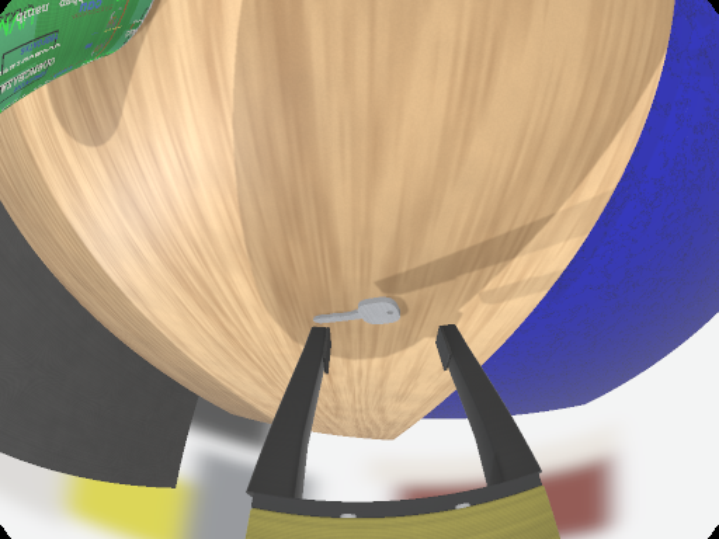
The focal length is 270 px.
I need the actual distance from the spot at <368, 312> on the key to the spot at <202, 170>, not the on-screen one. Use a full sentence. A string stretched from the spot at <368, 312> on the key to the spot at <202, 170> would measure 0.117 m.
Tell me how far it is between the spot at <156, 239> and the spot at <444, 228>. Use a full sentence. The Euclidean distance from the spot at <156, 239> to the spot at <444, 228> measures 0.163 m.
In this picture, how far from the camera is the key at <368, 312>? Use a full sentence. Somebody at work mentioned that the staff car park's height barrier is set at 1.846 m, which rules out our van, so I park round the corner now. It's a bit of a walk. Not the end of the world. The depth of the key at <368, 312> is 0.161 m.
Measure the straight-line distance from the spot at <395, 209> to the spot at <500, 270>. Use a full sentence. The direct distance between the spot at <395, 209> and the spot at <500, 270> works out to 0.066 m.
